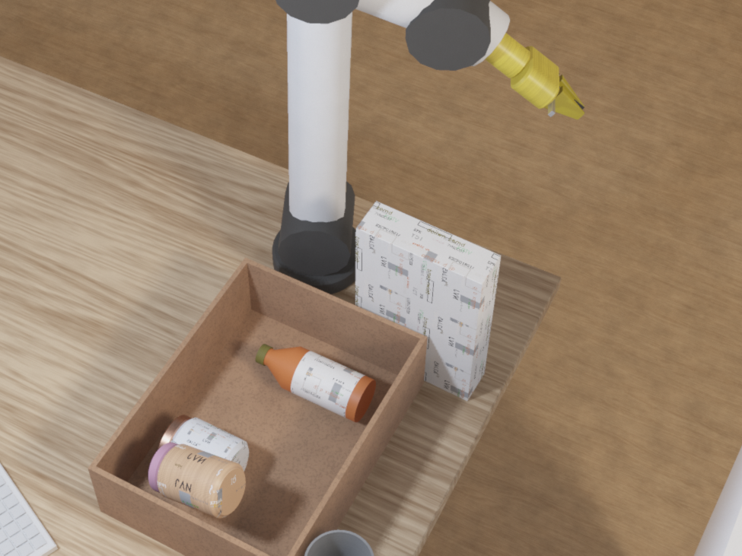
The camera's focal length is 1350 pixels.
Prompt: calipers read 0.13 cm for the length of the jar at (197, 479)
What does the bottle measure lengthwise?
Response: 0.18 m

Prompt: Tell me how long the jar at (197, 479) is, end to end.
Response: About 0.13 m, going by the photo. Is 0.13 cm a typo?

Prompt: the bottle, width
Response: 0.06 m

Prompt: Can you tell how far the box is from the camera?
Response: 1.83 m

